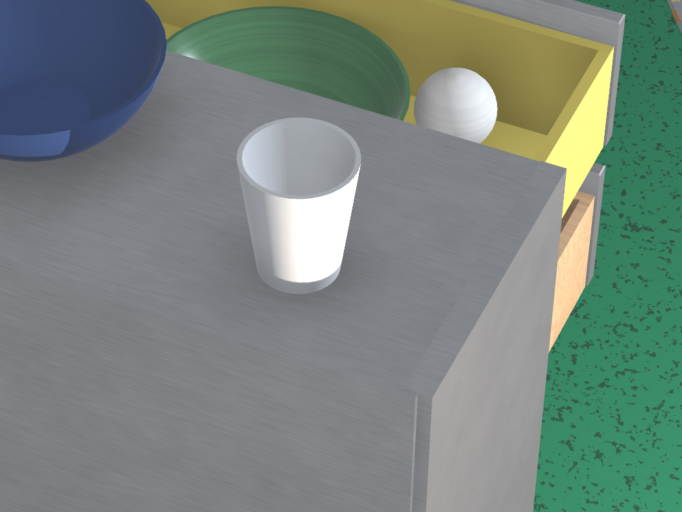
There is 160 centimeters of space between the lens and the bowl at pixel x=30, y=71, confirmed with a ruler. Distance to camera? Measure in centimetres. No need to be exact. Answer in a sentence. The range from the camera to the bowl at pixel x=30, y=71 is 160 centimeters.
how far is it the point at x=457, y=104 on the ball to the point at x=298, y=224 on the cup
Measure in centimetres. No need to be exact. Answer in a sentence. In the real scene, the point at x=457, y=104 on the ball and the point at x=298, y=224 on the cup are separated by 32 centimeters, point to point.
